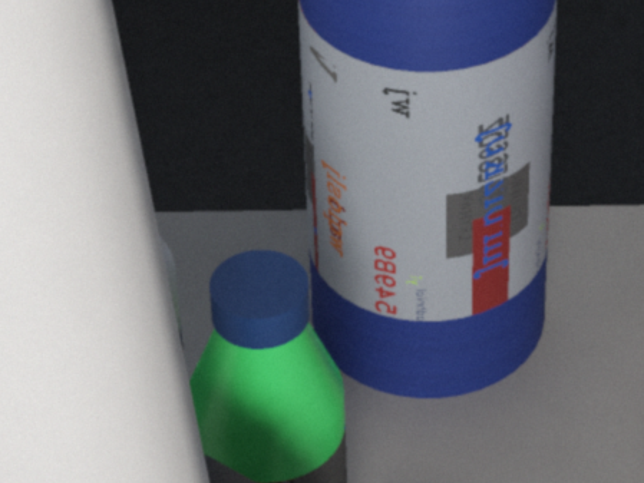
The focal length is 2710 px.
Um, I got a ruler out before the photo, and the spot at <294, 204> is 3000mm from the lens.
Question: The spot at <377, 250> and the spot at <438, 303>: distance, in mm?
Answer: 42

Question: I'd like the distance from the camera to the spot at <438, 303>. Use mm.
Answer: 1304

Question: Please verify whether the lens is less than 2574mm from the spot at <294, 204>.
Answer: no

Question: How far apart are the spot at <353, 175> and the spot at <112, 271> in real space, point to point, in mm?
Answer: 411

